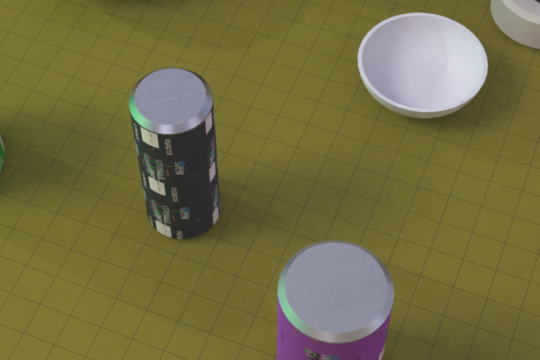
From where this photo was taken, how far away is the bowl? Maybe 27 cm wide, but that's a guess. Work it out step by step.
True span: about 9.6 cm
Endpoints: (358, 65), (487, 65)
Span in pixels = 487 - 358 = 129 px
Focal length: about 1120 px
Distance from the camera = focal length * true span / span in pixels = 1120 * 9.6 / 129 = 83.3 cm
